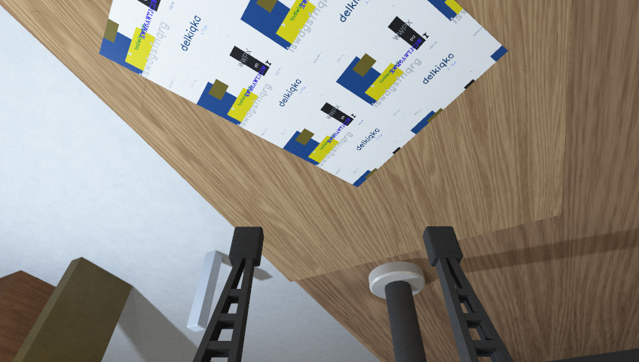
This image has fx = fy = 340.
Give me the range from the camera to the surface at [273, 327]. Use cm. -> 250.6
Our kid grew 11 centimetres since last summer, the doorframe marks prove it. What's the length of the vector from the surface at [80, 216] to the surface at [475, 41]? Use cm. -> 184.1
